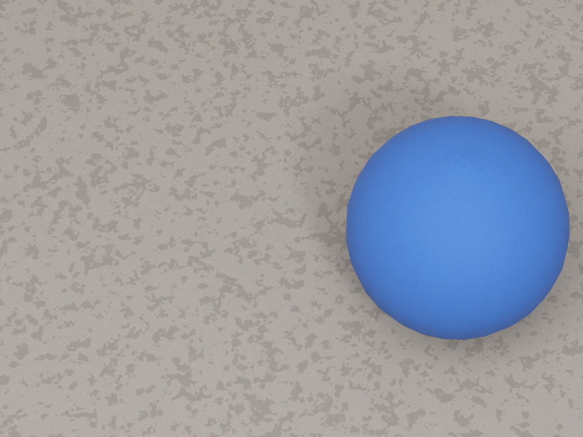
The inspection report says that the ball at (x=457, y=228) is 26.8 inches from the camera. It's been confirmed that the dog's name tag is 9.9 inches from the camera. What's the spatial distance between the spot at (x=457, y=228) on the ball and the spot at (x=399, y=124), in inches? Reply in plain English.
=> Measured point to point, the spot at (x=457, y=228) on the ball and the spot at (x=399, y=124) are 4.5 inches apart.
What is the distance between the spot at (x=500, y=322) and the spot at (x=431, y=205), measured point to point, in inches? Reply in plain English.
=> The segment joining the spot at (x=500, y=322) and the spot at (x=431, y=205) has a length of 1.9 inches.
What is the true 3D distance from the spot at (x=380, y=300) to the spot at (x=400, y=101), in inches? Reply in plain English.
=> The 3D distance between the spot at (x=380, y=300) and the spot at (x=400, y=101) comes to 4.5 inches.
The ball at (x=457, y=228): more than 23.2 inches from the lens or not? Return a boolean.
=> true
